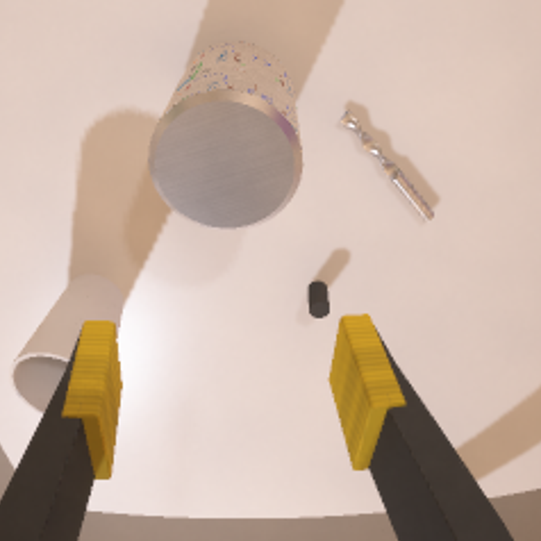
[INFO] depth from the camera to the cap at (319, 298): 41 centimetres
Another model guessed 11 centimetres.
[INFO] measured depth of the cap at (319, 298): 41 centimetres
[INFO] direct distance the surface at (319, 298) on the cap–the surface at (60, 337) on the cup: 19 centimetres
